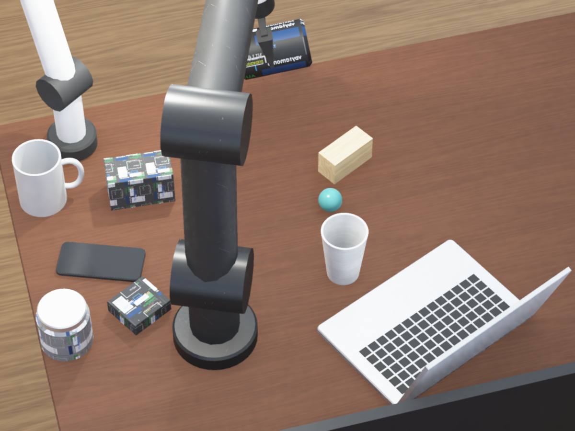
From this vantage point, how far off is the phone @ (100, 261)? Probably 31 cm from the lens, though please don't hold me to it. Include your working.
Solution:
Actual size ≈ 15.0 cm
Endpoints: (58, 258), (143, 265)
Apparent size = √((143 − 58)² + (265 − 258)²) = 85 px
Focal length ≈ 1750 px
Distance = focal length × actual size / apparent size = 1750 × 15.0 / 85 = 308.8 cm
